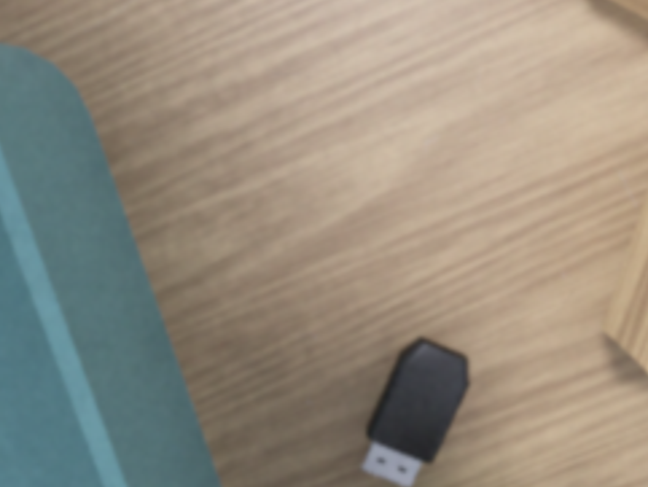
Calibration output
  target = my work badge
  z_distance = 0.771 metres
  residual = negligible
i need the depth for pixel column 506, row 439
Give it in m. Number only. 0.244
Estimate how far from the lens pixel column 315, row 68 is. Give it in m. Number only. 0.229
